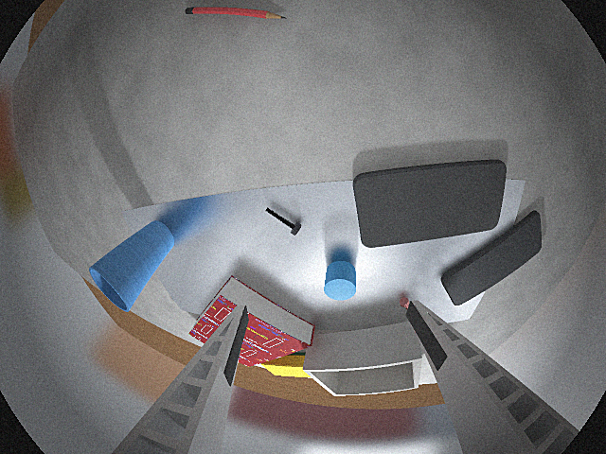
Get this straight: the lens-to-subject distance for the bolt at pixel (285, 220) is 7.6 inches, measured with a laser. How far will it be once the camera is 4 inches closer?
That comes to 3.6 inches.
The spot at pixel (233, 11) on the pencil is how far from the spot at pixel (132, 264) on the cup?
Straight line: 10 inches.
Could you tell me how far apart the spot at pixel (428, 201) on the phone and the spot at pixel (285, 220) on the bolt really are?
It comes to 5 inches.
